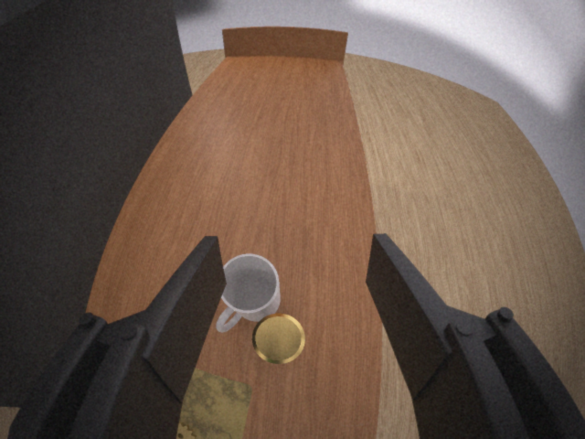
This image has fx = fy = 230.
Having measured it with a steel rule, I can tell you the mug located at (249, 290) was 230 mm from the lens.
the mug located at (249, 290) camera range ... 230 mm
